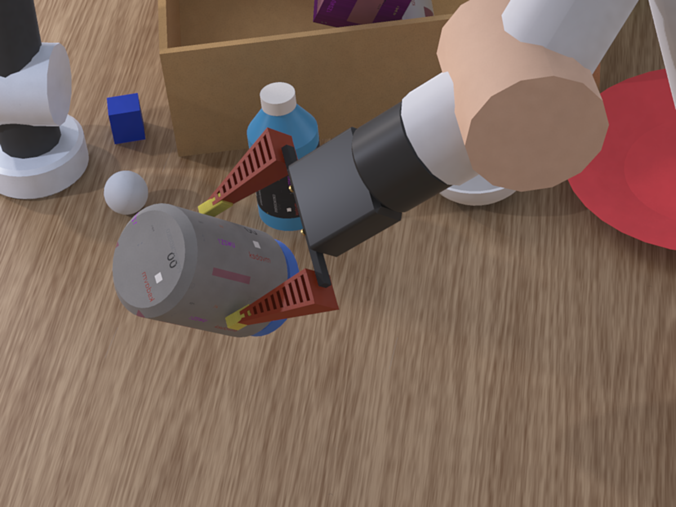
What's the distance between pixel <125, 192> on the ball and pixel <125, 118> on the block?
0.11 m.
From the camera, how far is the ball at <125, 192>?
1.61 m.
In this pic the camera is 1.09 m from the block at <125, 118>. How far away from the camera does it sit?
1.09 m.
